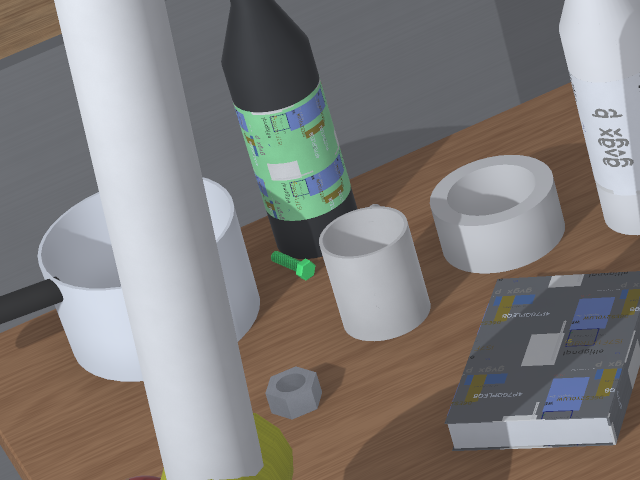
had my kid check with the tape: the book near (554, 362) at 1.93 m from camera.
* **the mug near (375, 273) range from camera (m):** 2.01
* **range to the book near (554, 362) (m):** 1.93
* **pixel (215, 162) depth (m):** 2.33
